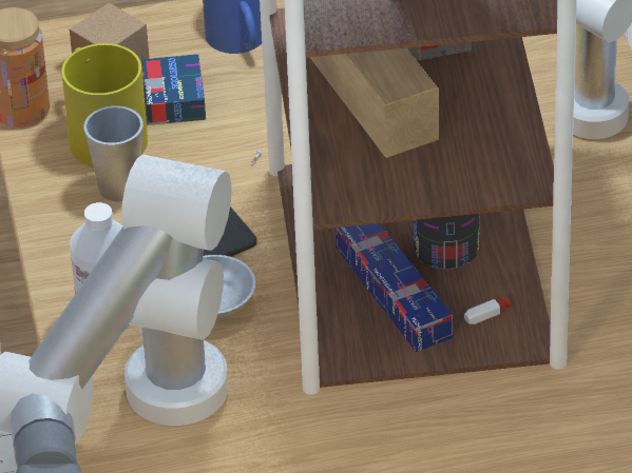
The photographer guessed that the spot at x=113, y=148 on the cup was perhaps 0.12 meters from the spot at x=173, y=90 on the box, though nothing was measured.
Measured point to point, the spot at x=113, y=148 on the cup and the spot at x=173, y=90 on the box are 0.19 meters apart.
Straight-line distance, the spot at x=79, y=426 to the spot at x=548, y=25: 0.67 meters.
